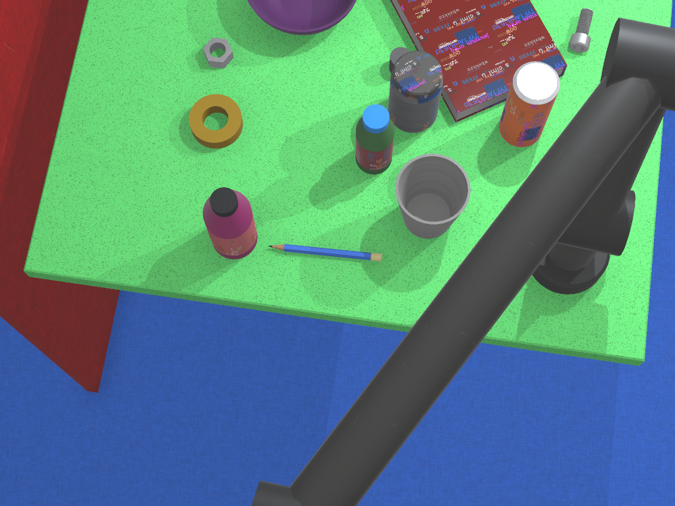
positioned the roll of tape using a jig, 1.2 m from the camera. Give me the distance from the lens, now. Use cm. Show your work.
Distance from the camera ≈ 120.0 cm (as stated)
No estimate is needed, so the answer is 120.0 cm.
